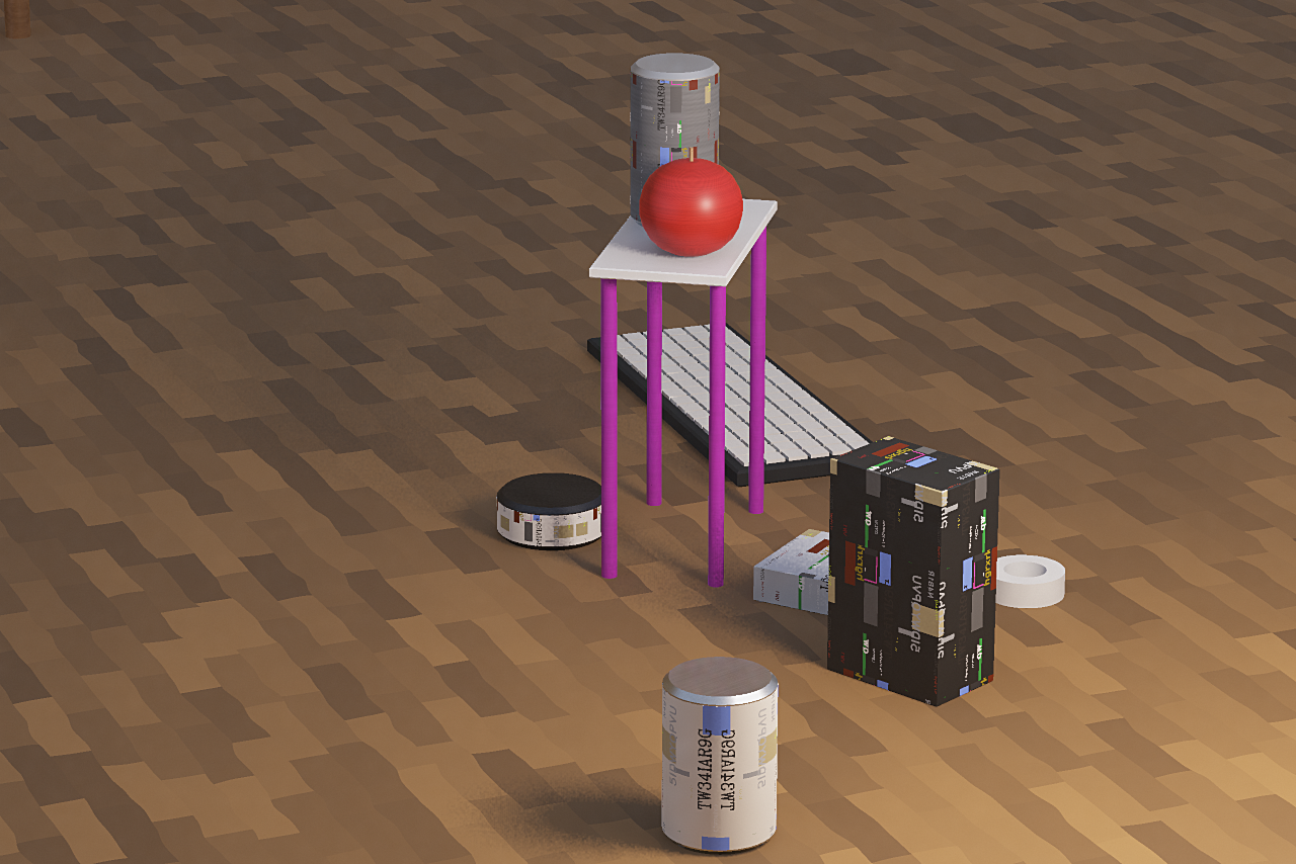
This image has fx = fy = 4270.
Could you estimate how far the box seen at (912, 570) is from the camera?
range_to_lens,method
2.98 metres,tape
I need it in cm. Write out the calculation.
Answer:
Distance ≈ 298.0 cm (your figure)
There's nothing to calculate: the depth is 298.0 cm.
